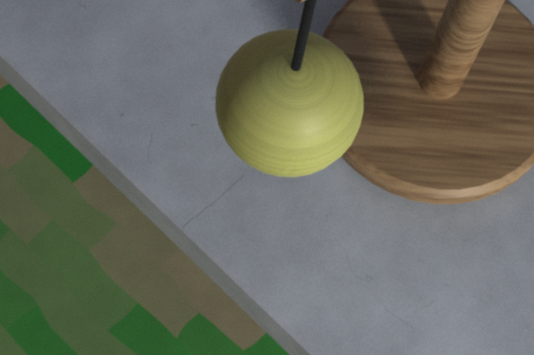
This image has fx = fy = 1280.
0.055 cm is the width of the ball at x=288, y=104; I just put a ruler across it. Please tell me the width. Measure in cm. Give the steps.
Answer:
0.055 cm can't be right, so I'll go by the picture.
Depth: about 47.7 cm
Edge pixels: (215, 103), (362, 103)
Span in the image = 362 - 215 = 147 px
Actual span = depth * span in the image / focal length = 47.7 * 147 / 1280 = 5.5 cm
